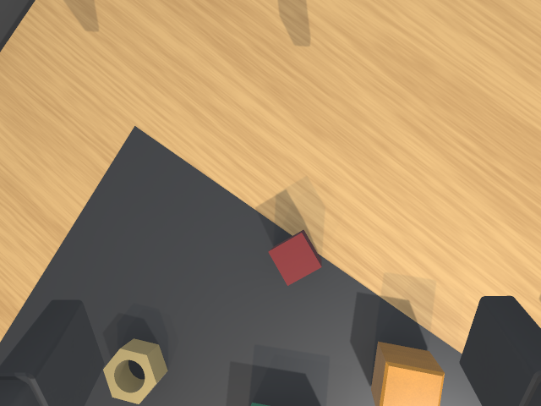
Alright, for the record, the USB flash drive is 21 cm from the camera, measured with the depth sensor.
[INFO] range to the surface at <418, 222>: 22 cm
